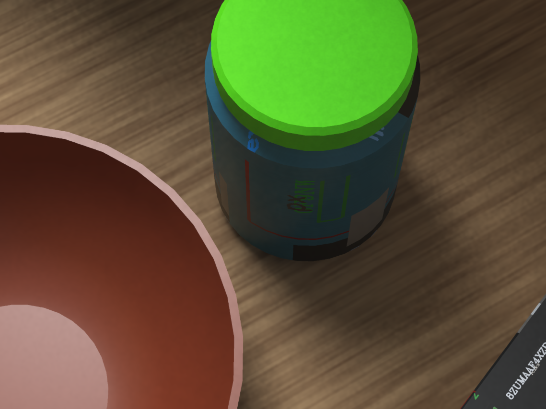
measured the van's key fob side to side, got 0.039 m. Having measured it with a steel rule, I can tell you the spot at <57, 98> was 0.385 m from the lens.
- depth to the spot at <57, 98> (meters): 0.385
